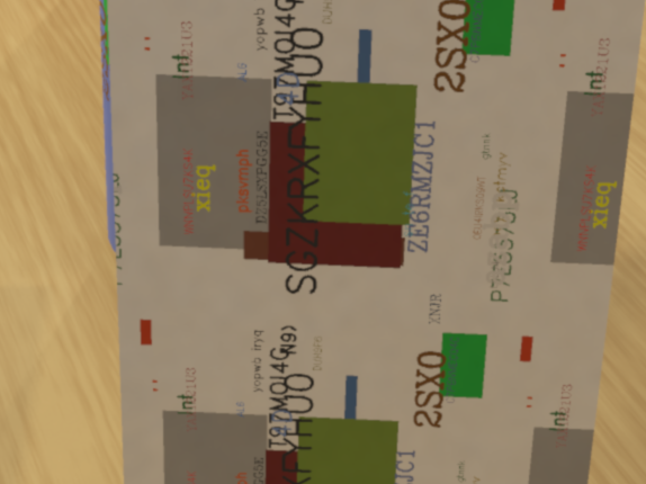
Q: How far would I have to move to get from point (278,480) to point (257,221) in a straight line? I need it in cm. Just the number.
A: 5.6
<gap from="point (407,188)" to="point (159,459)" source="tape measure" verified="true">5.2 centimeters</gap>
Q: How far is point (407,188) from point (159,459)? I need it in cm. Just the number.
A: 5.2
